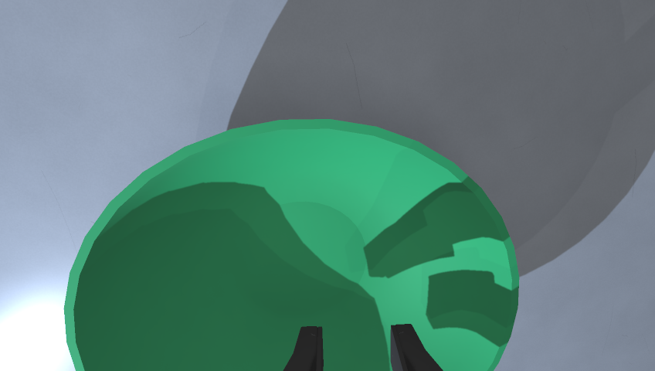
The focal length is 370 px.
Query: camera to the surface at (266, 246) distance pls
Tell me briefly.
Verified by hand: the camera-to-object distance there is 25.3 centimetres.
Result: Using the given value, 25.3 centimetres.
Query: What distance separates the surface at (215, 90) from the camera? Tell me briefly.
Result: That's 21.7 centimetres.
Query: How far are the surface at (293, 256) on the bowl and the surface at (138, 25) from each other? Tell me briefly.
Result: It comes to 16.8 centimetres.
